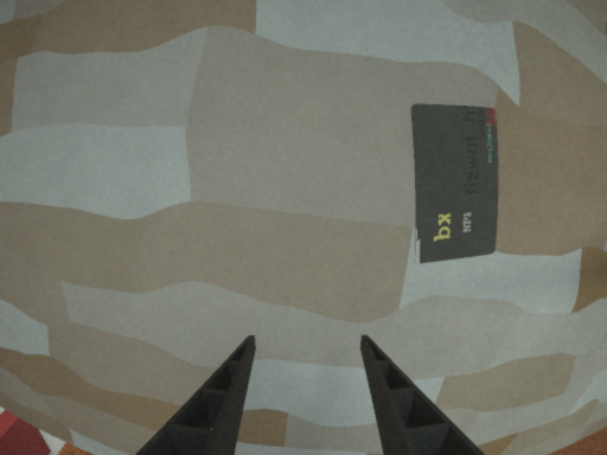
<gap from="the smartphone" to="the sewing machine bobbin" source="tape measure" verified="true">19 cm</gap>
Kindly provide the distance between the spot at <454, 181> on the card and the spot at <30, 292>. Around 29.6 cm.
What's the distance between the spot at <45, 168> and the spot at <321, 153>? Around 17.3 cm.
